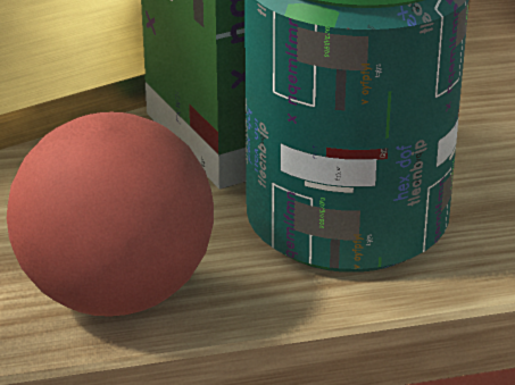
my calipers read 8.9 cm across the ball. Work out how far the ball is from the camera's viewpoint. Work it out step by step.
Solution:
Actual span = 8.9 cm (as stated)
Opposite edges: (7, 214), (213, 214)
Apparent span = 213 - 7 = 206 px
Focal length ≈ 1230 px
Depth = focal length · actual span / apparent span = 1230 · 8.9 / 206 = 53.1 cm
